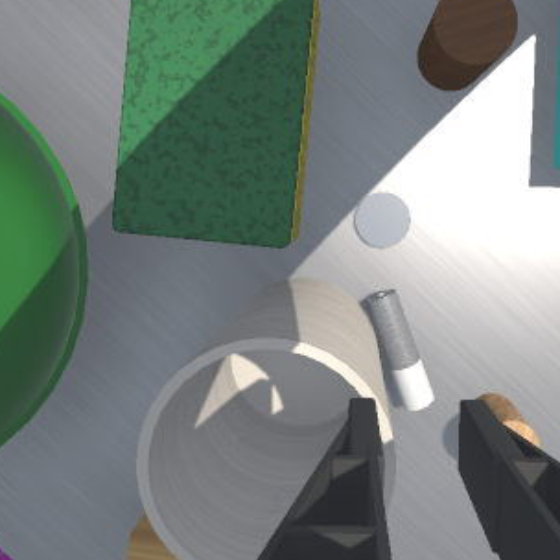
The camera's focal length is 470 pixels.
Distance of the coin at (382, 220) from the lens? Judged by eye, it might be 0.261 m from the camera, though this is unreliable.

It's about 0.199 m away.

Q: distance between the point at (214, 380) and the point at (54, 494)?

They're about 0.106 m apart.

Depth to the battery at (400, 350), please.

The battery at (400, 350) sits about 0.196 m away.

